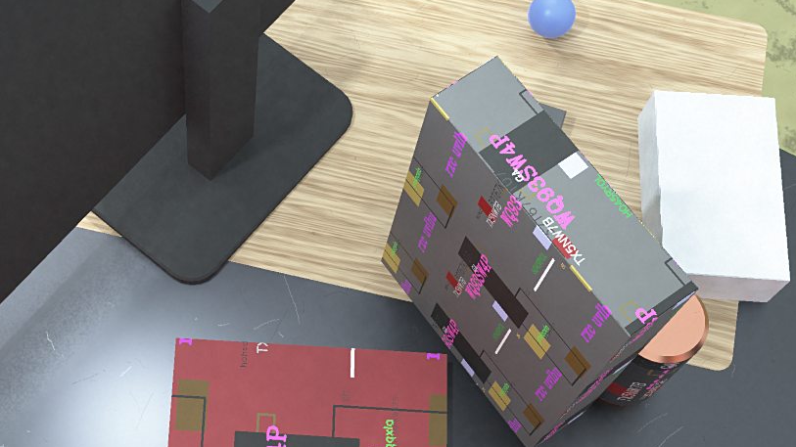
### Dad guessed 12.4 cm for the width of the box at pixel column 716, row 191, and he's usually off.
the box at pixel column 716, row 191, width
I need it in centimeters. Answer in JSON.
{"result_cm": 10.7}

